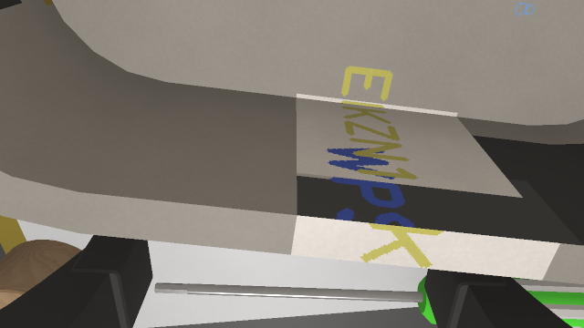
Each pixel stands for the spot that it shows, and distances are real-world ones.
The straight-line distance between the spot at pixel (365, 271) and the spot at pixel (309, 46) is 76 millimeters.
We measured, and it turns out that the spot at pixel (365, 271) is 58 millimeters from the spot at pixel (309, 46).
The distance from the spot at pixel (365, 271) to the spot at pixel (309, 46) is 58 millimeters.
